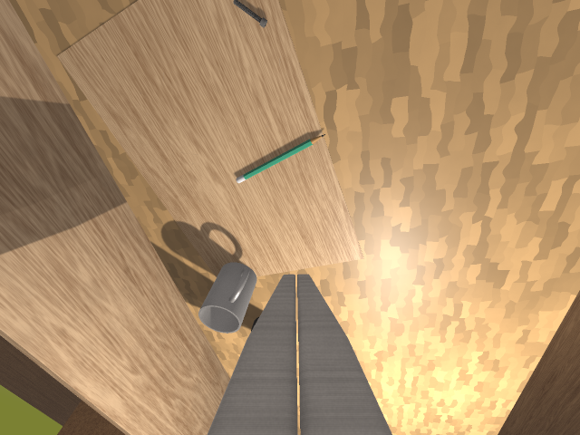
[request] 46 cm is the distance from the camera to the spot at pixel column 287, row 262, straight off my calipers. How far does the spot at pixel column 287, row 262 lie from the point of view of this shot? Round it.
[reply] 46 cm
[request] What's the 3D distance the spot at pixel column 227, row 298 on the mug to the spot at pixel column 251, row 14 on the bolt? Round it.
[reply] About 37 cm
